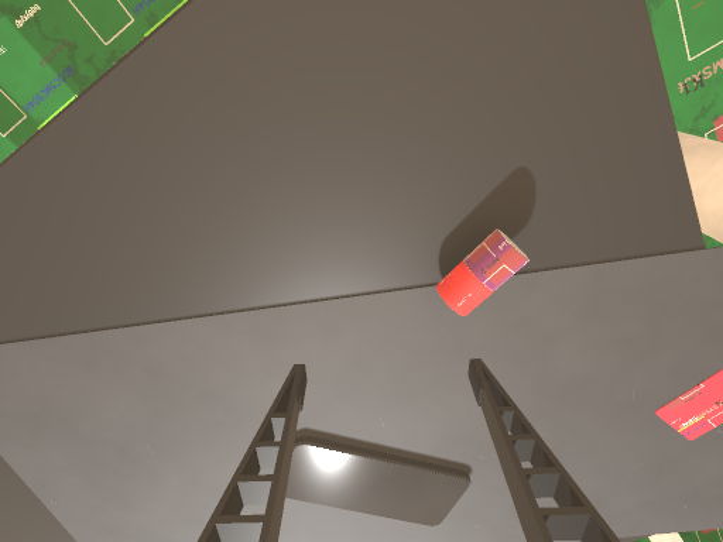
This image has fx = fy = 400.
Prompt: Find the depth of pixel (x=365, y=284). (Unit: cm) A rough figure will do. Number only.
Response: 26

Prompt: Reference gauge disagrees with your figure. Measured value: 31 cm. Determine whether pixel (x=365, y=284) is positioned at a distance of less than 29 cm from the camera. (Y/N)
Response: N

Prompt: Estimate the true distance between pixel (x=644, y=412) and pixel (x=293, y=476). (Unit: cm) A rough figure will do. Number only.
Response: 34

